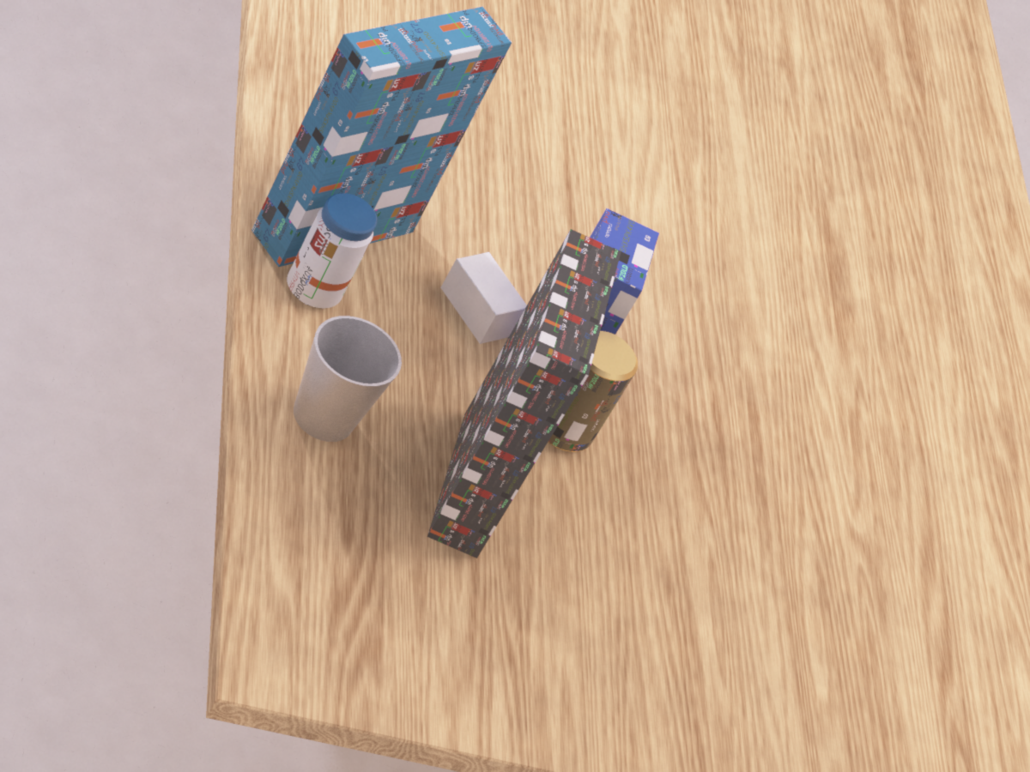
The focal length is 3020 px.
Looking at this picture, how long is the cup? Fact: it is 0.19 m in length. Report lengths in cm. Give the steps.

True size = 19.0 cm (your figure)
There's nothing to calculate: the length is 19.0 cm.
